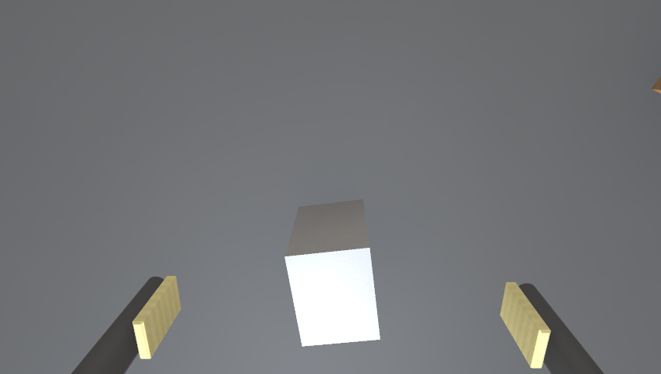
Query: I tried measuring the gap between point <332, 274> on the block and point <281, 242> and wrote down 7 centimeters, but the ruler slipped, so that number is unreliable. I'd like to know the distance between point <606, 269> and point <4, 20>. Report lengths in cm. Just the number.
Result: 24.2
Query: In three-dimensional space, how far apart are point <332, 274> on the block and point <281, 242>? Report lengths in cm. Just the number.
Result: 4.6
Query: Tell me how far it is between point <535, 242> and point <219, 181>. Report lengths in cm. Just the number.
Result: 12.6
